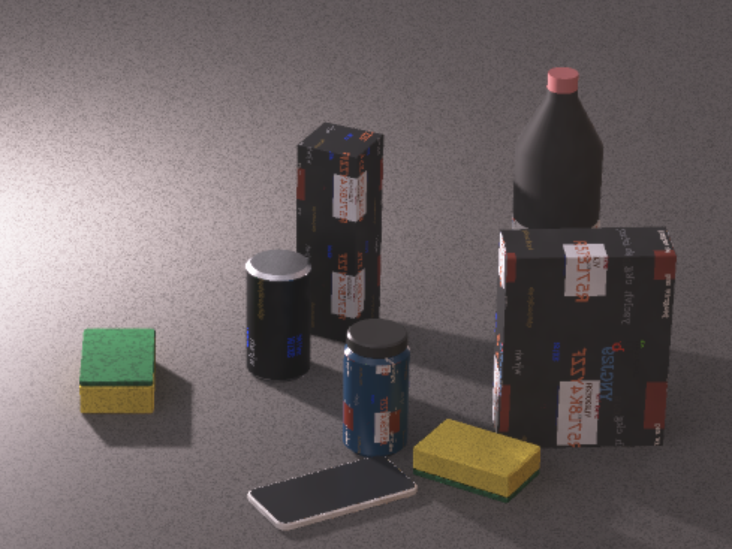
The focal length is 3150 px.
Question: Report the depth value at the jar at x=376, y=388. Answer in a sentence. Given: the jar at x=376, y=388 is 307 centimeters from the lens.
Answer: It's 307 centimeters.

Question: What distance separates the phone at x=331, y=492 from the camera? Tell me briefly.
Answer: Depth: 304 centimeters.

